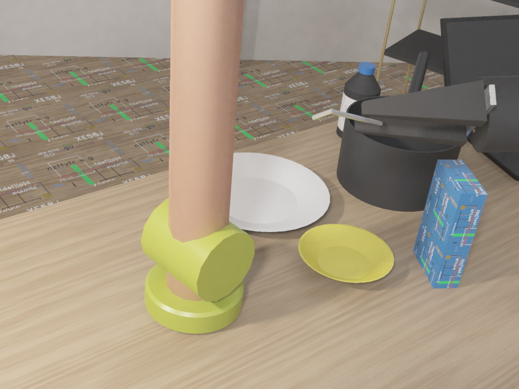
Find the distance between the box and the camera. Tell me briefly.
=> 1064 mm or so.
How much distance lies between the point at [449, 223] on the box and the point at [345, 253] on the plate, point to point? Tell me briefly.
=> About 169 mm, straight-line.
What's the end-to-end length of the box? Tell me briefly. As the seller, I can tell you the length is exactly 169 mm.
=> It's 169 mm long.
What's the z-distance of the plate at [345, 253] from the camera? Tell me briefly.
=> That's 1082 mm.
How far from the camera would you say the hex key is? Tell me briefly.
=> The depth is 767 mm.
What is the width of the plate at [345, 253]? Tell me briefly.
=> 131 mm wide.
